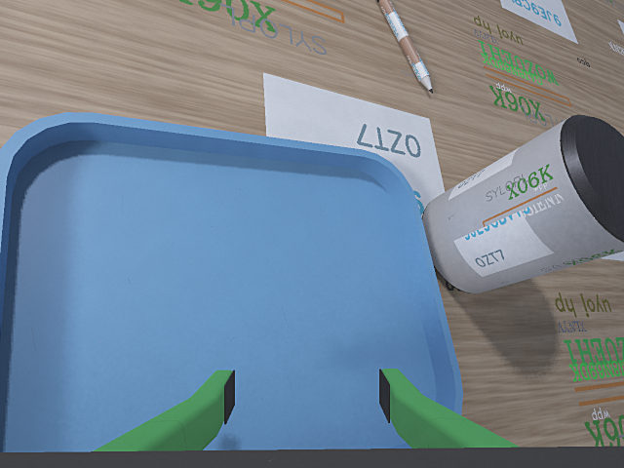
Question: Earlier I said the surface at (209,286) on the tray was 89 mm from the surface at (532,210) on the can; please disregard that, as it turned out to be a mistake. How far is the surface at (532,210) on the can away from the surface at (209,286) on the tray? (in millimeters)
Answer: 167

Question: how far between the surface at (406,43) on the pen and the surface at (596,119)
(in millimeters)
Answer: 175

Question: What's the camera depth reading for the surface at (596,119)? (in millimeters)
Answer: 219

